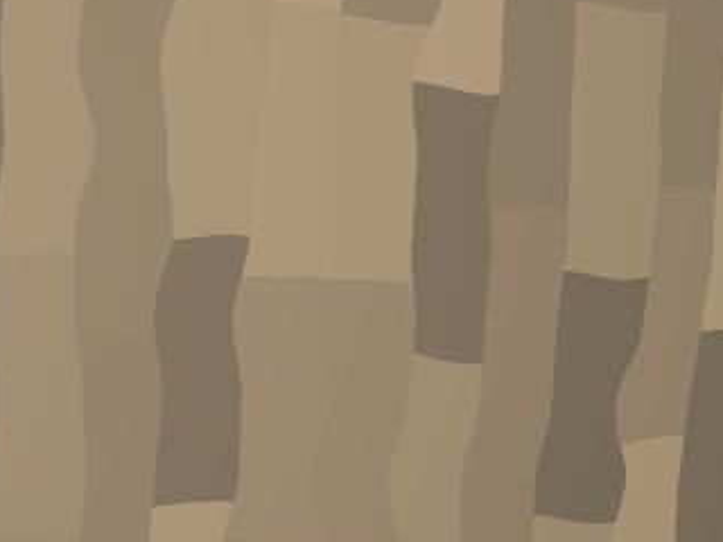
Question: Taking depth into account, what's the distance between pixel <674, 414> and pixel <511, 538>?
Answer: 8.6 centimetres

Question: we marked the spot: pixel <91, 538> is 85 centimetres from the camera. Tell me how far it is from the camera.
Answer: 85 centimetres

